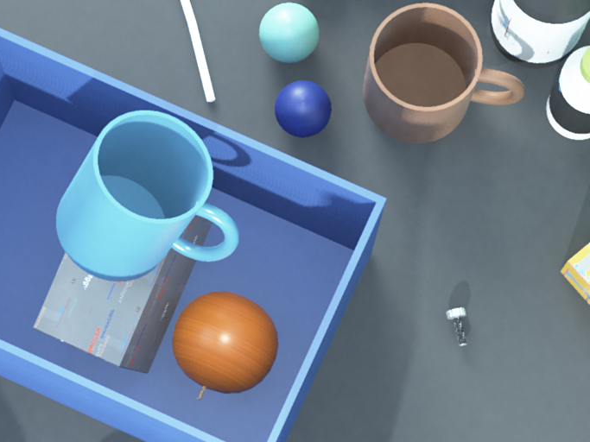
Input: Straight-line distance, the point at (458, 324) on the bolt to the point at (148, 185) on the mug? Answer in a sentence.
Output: Taking depth into account, the point at (458, 324) on the bolt and the point at (148, 185) on the mug are 0.26 meters apart.
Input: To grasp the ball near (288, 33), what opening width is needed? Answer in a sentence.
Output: The true width of the ball near (288, 33) is 0.04 meters.
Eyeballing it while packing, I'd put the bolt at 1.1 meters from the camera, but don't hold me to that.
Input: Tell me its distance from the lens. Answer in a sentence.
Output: The range from the camera to the bolt is 1.61 meters.
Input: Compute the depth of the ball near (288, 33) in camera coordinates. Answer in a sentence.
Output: The ball near (288, 33) has a depth from the camera of 1.62 meters.
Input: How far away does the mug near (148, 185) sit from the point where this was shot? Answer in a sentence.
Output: Relative to the camera, the mug near (148, 185) sits at a depth of 1.53 meters.
